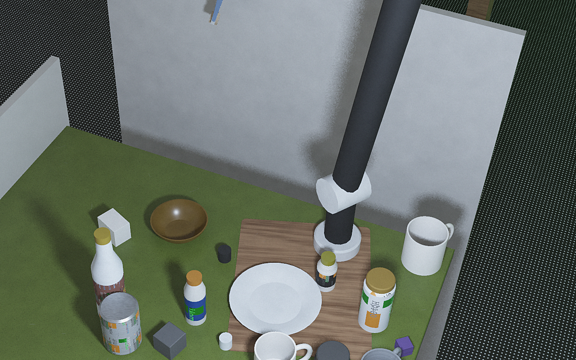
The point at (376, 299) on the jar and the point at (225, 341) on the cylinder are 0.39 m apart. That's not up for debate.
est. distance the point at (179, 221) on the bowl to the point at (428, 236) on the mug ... 0.7 m
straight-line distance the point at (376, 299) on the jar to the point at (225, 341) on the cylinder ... 0.39 m
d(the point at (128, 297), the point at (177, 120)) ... 1.07 m
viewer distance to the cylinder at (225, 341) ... 2.27 m
